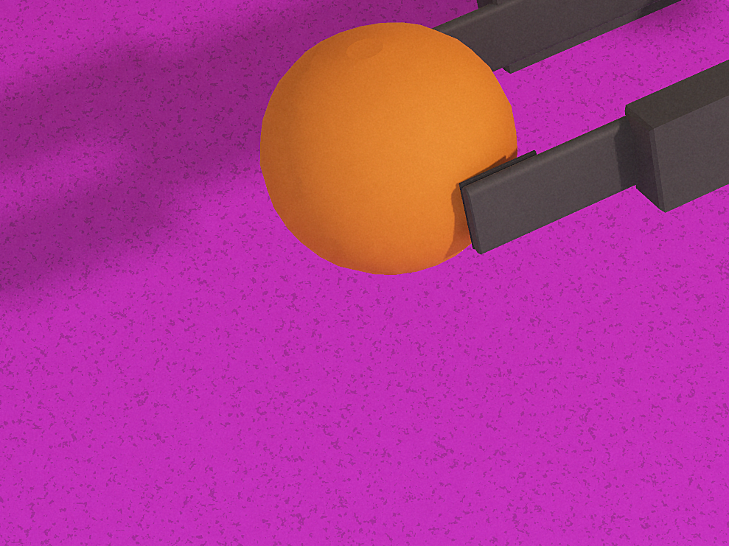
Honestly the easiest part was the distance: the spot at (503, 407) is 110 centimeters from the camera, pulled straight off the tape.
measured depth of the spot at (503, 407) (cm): 110
